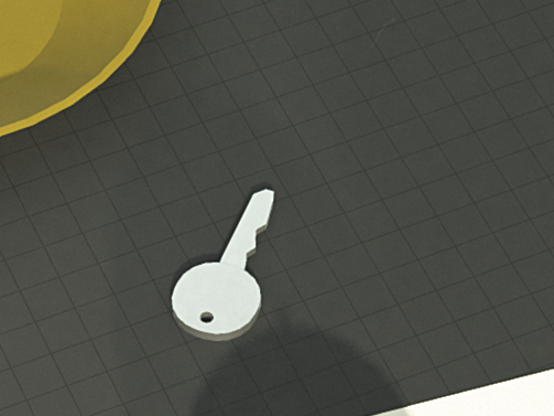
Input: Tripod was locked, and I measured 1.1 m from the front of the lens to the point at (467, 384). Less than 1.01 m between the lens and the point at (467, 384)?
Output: Nope.
